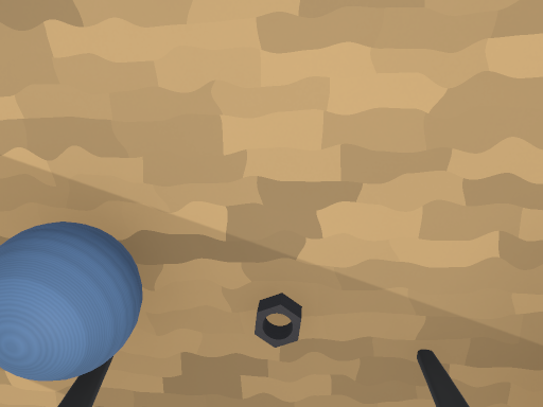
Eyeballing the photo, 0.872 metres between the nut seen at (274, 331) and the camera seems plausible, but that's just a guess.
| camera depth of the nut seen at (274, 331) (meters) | 0.13 |
